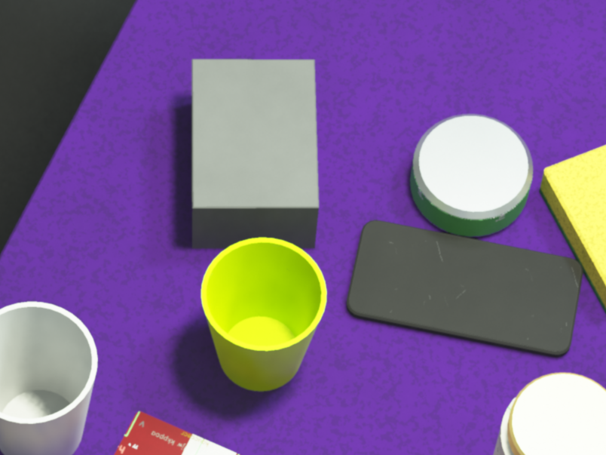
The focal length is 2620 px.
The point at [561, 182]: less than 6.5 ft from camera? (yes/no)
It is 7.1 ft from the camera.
no
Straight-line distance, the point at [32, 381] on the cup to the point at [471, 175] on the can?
1.3 ft
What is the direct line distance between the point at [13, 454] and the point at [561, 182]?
1.7 ft
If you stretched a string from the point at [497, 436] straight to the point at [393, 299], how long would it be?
0.5 ft
